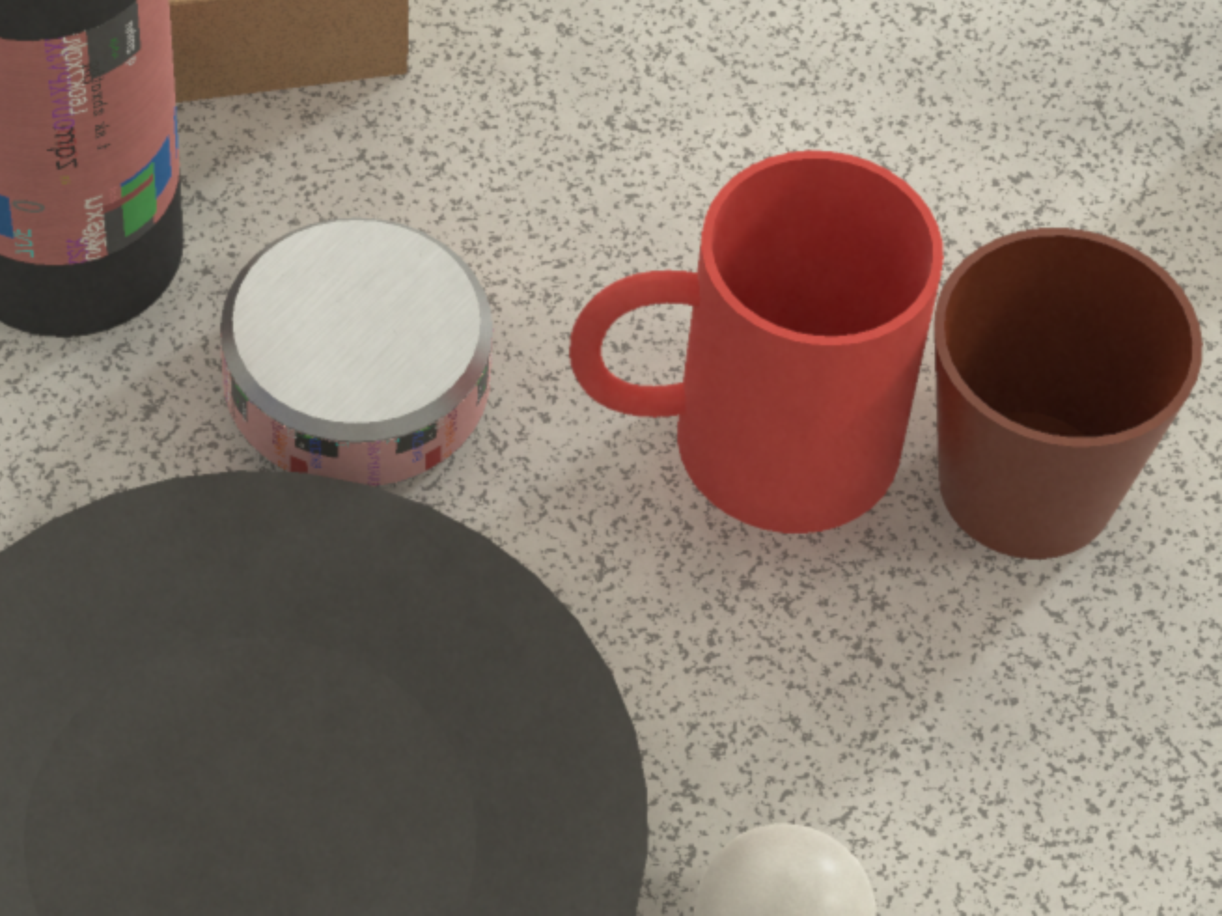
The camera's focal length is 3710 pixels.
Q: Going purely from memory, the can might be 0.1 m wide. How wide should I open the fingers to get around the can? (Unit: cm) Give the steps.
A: Depth ≈ 114.8 cm
Endpoints: (222, 352), (491, 352)
Apparent span = 491 − 222 = 269 px
Real span = depth × apparent span ÷ focal length = 114.8 × 269 ÷ 3710 = 8.3 cm
